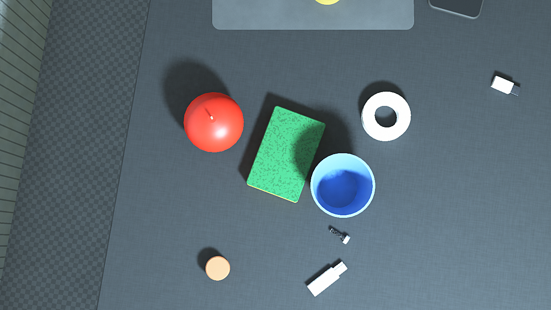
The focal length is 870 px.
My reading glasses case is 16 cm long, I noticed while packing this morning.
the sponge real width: 7 cm.
